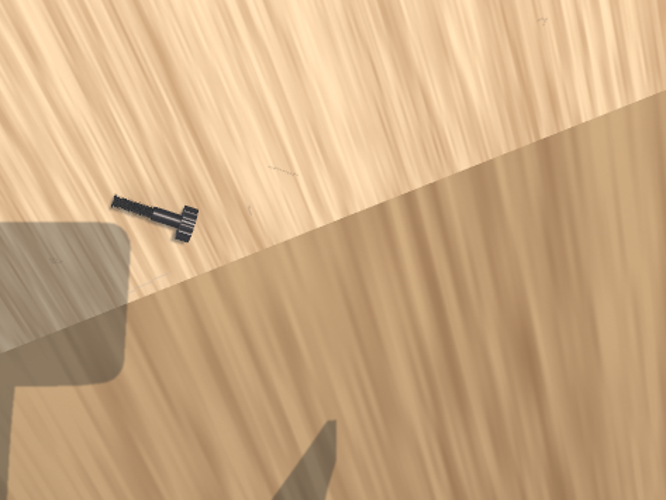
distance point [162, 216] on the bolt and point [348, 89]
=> 2.3 in.
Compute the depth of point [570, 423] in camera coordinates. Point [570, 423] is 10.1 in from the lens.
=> 10.1 in.
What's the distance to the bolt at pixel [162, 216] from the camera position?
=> 7.8 in.
